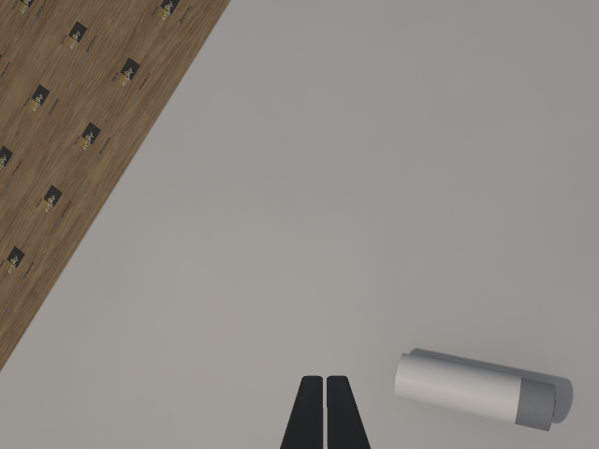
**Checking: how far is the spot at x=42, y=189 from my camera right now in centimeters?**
The depth is 147.6 centimeters.

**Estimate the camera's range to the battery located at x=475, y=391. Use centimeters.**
The camera is 28.4 centimeters from the battery located at x=475, y=391.

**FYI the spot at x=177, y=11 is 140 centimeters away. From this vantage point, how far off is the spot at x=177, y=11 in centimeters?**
140 centimeters from the camera.

